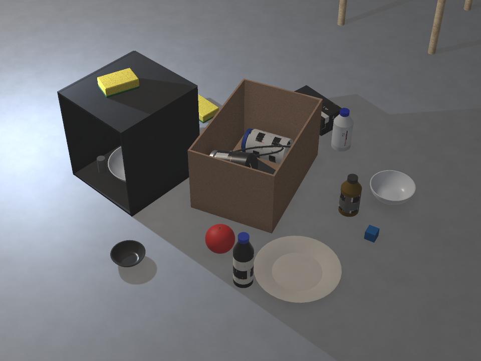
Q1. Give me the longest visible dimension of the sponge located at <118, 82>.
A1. 0.11 meters

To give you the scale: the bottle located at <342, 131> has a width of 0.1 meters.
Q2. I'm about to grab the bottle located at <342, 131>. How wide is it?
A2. 0.1 meters

